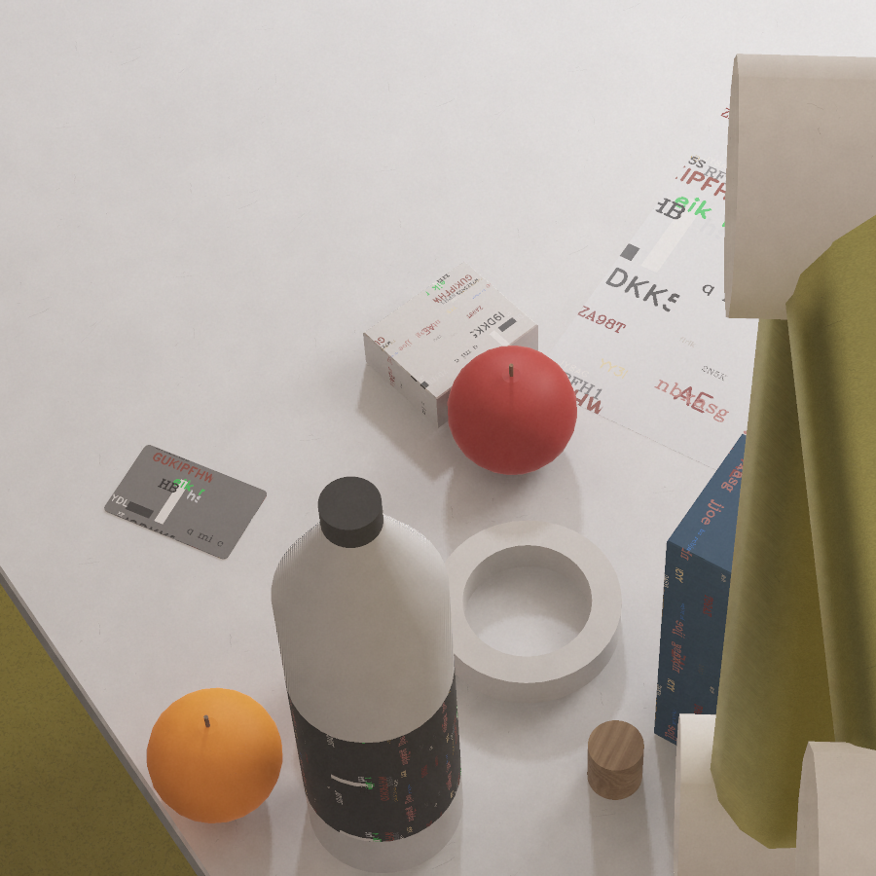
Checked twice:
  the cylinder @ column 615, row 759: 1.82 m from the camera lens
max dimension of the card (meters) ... 0.11
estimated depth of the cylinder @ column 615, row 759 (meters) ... 1.82
